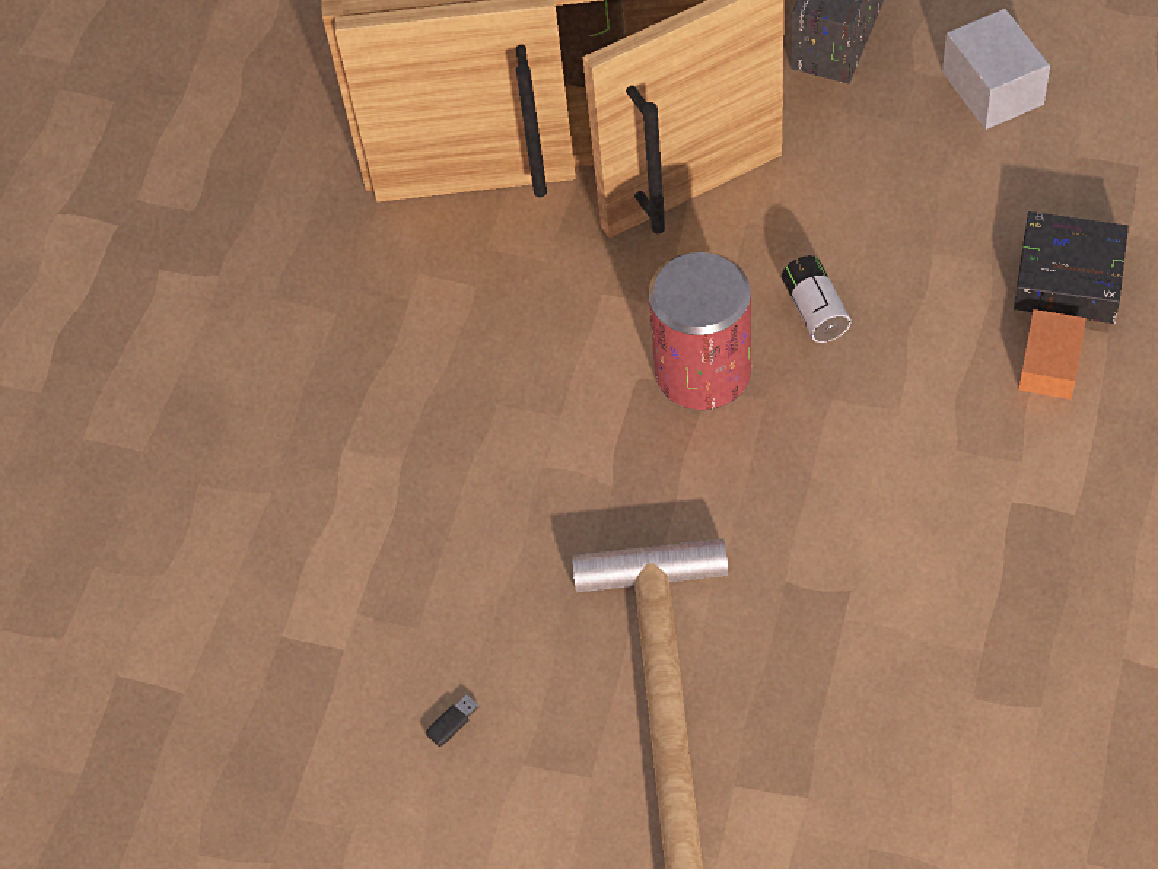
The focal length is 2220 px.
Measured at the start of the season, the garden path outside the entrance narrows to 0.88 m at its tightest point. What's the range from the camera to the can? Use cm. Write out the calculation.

Real size ≈ 7.1 cm
Edge pixels: (652, 330), (750, 330)
Size in the image = 750 - 652 = 98 px
Distance = focal length × real size / size in the image = 2220 × 7.1 / 98 = 160.8 cm
